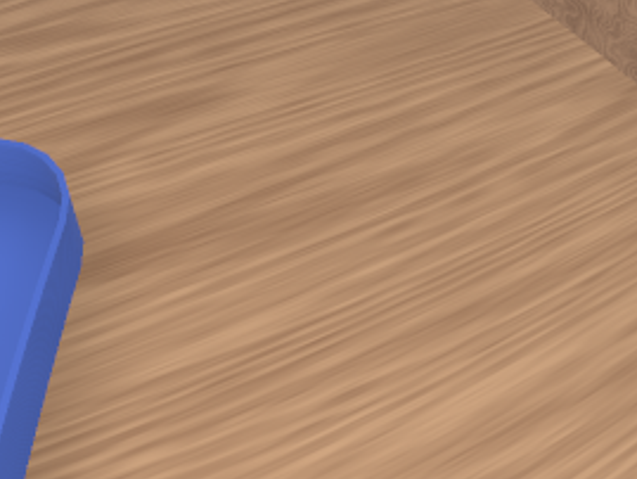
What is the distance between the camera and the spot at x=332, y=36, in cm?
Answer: 49.1cm
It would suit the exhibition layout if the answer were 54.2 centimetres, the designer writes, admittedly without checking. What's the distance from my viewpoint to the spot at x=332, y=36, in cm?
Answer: 49.1cm
